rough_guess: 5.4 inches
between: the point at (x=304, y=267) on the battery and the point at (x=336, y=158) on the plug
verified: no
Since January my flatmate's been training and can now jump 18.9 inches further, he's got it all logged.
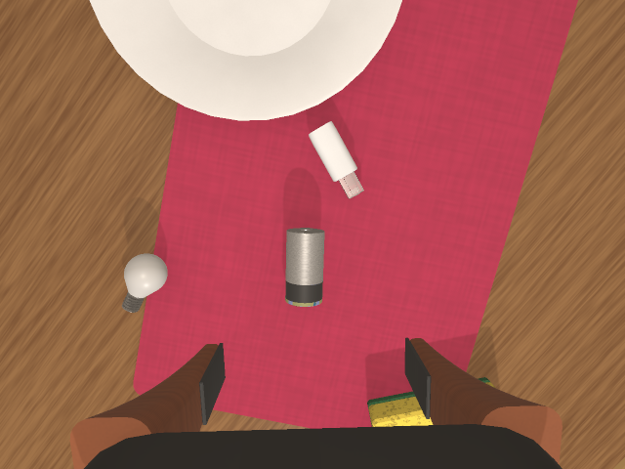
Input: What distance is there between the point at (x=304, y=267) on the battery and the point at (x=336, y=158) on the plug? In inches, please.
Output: 2.9 inches
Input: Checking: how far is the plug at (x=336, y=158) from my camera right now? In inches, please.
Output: 9.8 inches
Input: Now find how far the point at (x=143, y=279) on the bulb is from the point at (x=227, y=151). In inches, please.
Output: 4 inches
